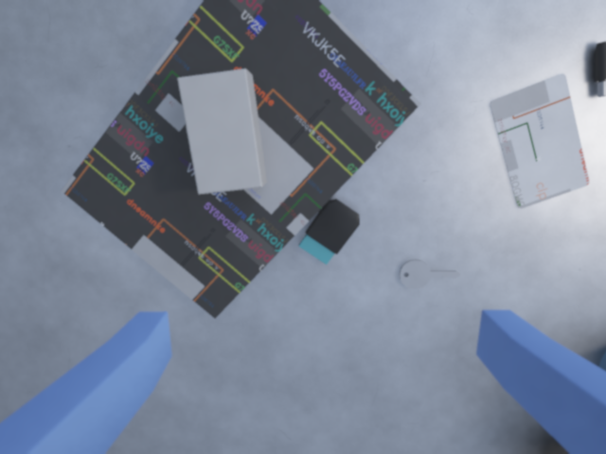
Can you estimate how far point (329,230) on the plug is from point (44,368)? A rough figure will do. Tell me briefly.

Approximately 29 cm.

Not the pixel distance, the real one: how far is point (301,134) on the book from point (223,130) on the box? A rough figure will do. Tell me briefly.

That's roughly 6 cm.

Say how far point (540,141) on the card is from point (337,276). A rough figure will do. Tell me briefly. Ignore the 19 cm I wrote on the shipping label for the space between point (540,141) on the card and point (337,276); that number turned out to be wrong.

18 cm or so.

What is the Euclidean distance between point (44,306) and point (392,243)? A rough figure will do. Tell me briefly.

About 31 cm.

